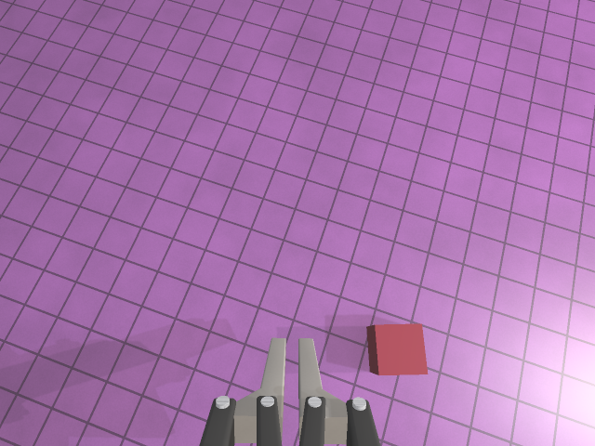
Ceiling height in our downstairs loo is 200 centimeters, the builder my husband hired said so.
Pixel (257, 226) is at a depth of 23.3 centimeters.
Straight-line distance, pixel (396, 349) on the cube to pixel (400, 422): 4.4 centimeters.
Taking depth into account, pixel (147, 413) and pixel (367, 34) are 28.4 centimeters apart.
